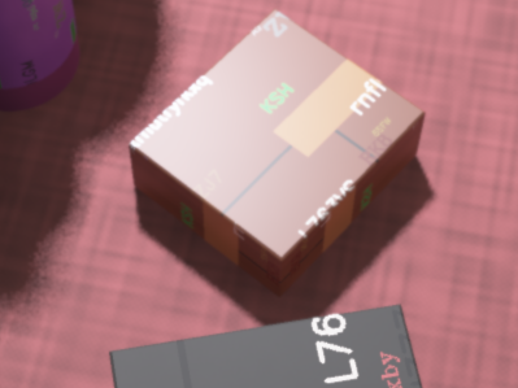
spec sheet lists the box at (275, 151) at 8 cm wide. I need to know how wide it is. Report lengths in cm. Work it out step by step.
Real size ≈ 8.0 cm (as stated)
No estimate is needed, so the answer is 8.0 cm.
